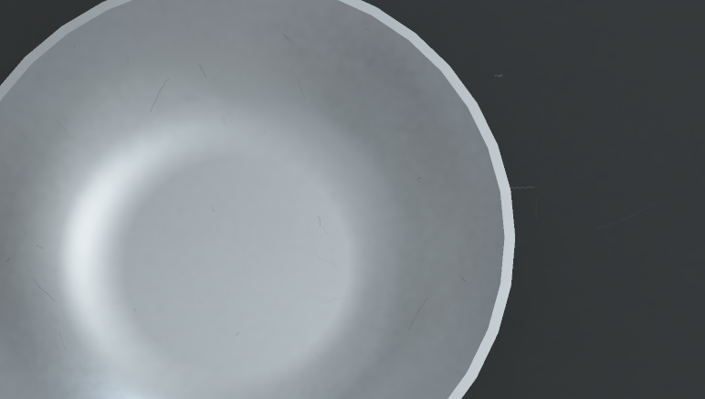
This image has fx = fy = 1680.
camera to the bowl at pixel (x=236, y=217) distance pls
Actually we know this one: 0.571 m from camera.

That's 0.571 m.

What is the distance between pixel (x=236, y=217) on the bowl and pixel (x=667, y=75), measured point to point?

I get 0.159 m.

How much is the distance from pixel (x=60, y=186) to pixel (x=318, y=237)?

Straight line: 0.088 m.

